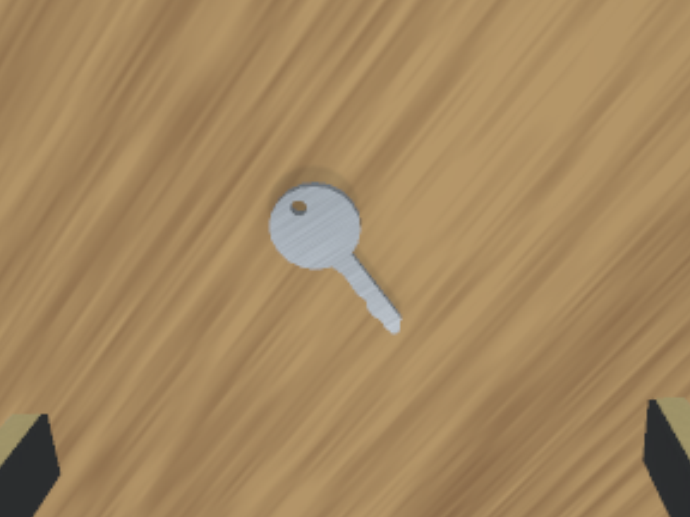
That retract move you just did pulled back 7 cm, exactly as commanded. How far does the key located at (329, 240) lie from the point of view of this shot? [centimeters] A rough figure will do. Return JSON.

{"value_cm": 17}

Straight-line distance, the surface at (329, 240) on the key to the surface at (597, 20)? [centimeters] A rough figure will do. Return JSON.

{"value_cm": 8}

